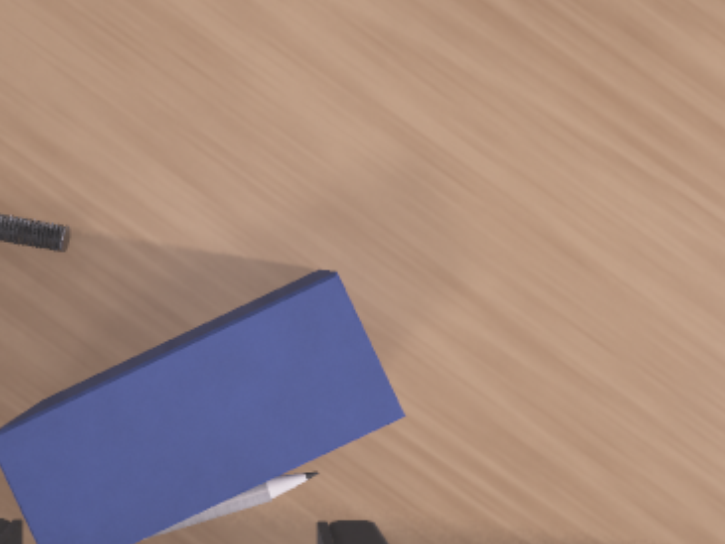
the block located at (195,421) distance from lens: 24.1 centimeters
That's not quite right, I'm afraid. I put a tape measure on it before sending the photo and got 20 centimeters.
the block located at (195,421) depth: 20 centimeters
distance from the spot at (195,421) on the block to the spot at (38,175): 11.3 centimeters
